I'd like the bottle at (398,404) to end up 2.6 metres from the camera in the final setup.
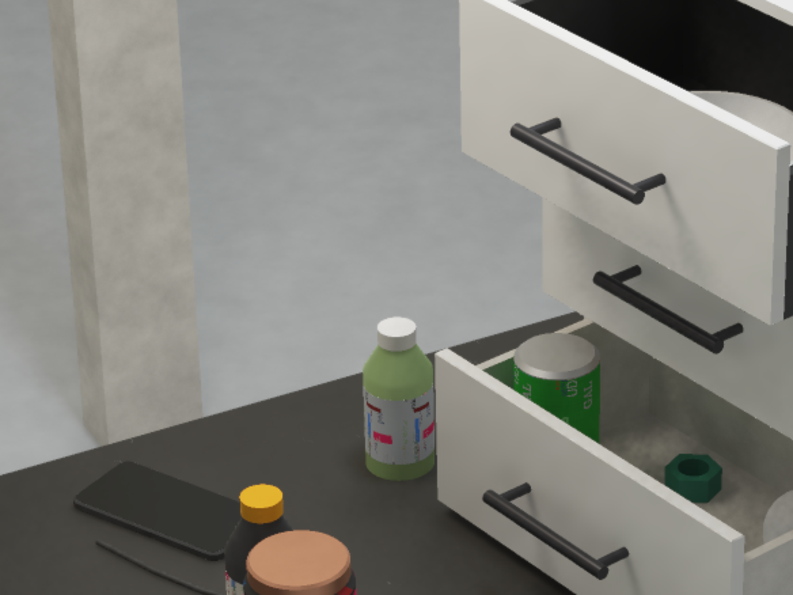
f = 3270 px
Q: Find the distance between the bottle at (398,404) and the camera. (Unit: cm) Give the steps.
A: Actual size ~ 13.2 cm
Edges: (396, 318), (401, 479)
Apparent size = sqrt((401 - 396)**2 + (479 - 318)**2) = 161 px
Distance from the camera = focal length * actual size / apparent size = 3270 * 13.2 / 161 = 268.1 cm
